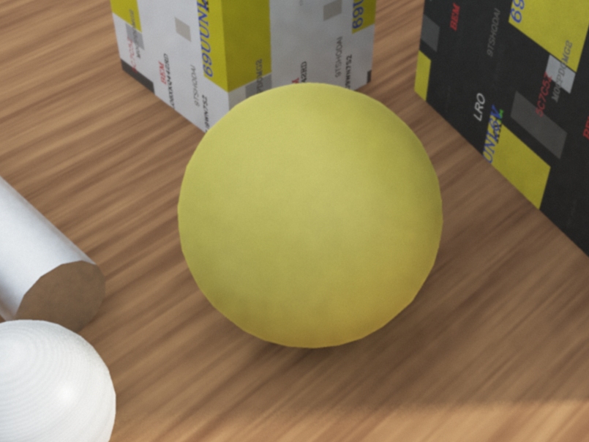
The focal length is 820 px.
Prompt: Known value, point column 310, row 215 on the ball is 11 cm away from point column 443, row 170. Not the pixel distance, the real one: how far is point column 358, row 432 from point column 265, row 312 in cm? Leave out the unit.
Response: 4.1

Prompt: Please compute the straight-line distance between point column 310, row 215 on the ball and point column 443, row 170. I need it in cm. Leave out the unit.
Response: 11

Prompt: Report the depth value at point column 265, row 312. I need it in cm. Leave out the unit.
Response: 18.7

